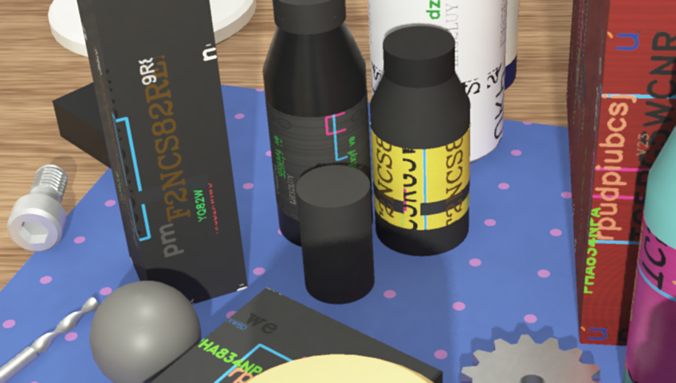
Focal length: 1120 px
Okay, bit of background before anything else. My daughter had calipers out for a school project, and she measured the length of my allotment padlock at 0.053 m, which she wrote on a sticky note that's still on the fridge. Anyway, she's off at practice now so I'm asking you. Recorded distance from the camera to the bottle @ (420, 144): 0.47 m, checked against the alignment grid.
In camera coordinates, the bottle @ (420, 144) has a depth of 0.47 m.
